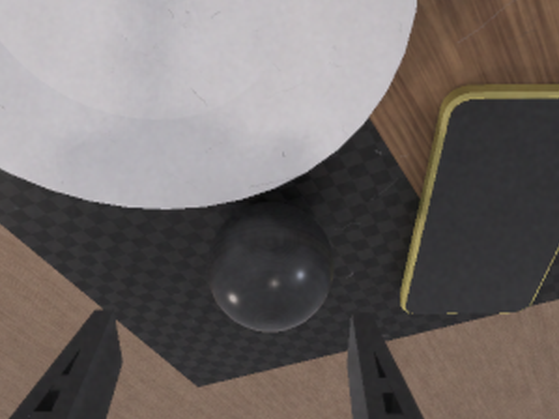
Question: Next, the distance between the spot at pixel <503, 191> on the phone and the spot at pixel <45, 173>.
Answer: 19.6 cm

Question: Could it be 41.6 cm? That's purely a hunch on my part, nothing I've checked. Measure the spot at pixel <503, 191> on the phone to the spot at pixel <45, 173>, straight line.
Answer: 19.6 cm

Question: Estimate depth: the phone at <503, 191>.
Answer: 24.6 cm

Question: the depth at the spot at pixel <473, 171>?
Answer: 23.7 cm

